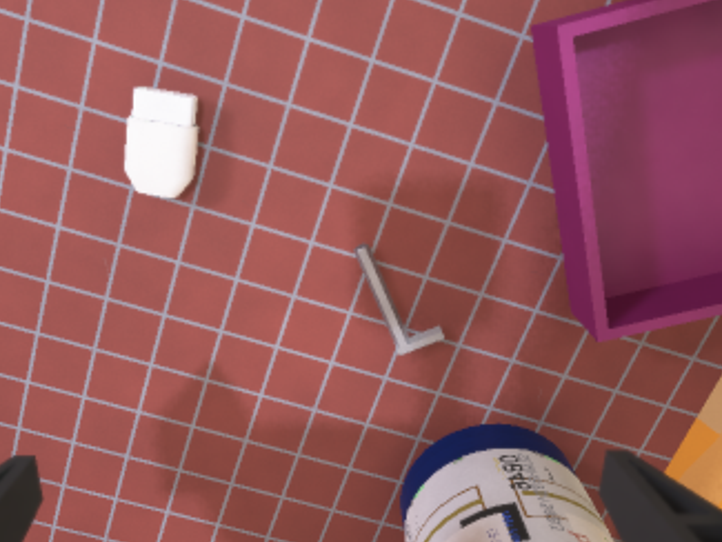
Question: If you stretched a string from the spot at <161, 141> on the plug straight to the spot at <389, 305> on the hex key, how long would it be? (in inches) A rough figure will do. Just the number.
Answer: 3

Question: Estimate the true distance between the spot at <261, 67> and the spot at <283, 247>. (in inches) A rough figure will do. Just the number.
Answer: 2

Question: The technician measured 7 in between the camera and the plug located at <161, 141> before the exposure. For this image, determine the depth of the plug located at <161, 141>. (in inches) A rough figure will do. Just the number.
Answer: 7

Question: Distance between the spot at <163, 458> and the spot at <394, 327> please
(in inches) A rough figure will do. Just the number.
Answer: 4

